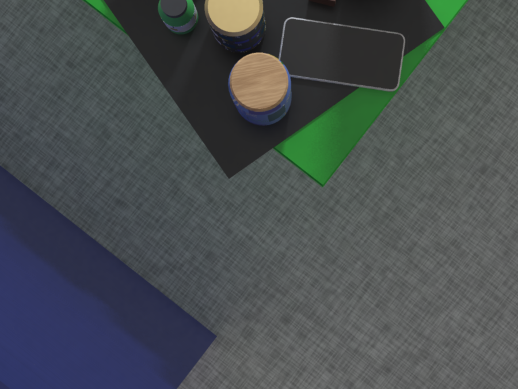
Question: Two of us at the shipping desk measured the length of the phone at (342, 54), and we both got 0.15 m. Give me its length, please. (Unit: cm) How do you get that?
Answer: Physical size ≈ 15.0 cm (your figure)
Answer: 15.0 cm
